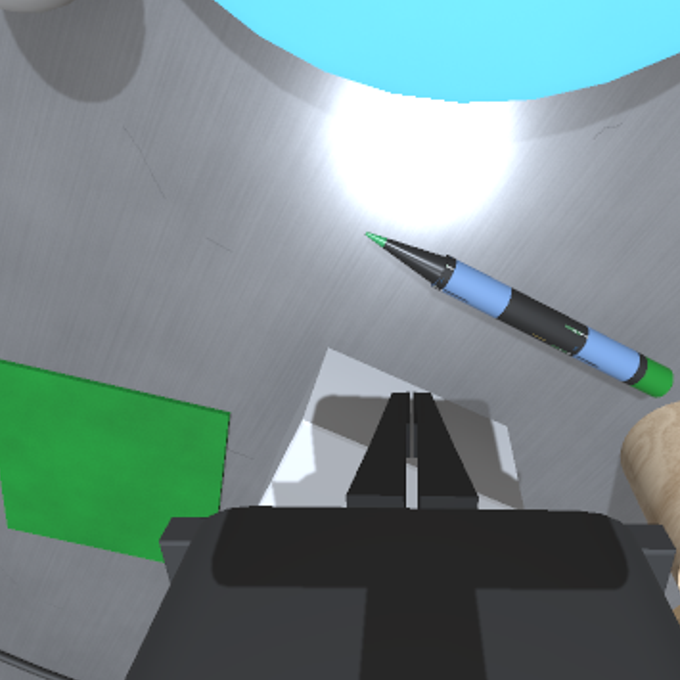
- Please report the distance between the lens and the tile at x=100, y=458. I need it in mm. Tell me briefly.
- 234 mm from the camera.
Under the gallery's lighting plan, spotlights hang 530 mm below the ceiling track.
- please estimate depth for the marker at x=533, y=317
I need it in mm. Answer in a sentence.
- It's about 156 mm away.
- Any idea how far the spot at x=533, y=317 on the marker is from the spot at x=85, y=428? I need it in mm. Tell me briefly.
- ~189 mm
